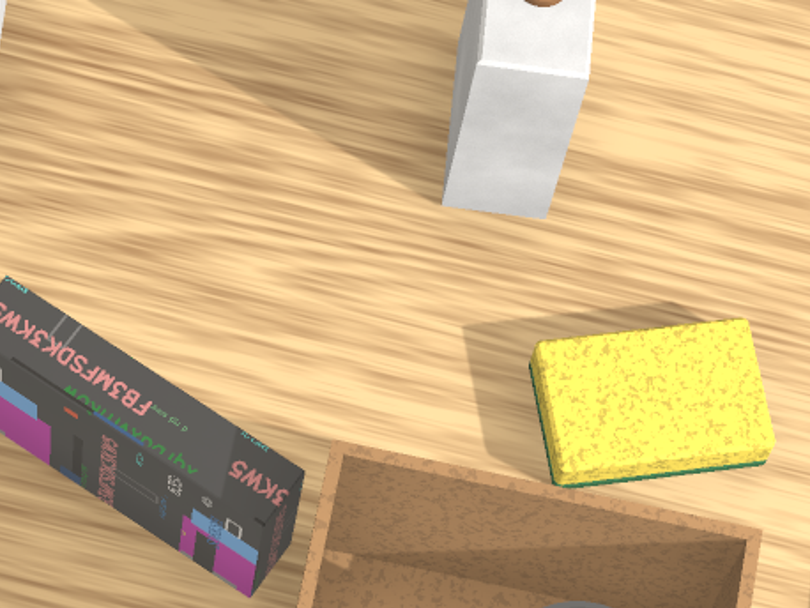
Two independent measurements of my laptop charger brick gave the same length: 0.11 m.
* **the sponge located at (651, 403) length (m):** 0.11
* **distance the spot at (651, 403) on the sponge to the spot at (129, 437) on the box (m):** 0.27
